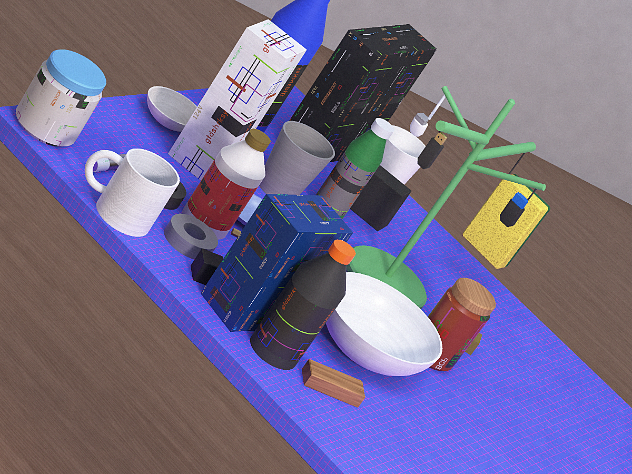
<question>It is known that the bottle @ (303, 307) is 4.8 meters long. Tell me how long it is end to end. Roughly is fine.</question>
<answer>I think there's been a mix-up: it looks like 0.2 meters, not 4.8 meters.</answer>
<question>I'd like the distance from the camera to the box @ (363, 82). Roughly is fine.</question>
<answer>Roughly 2.9 meters.</answer>
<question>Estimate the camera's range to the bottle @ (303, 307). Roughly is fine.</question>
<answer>Roughly 2.4 meters.</answer>
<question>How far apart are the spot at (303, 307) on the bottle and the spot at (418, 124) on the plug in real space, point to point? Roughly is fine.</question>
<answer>Roughly 0.4 meters.</answer>
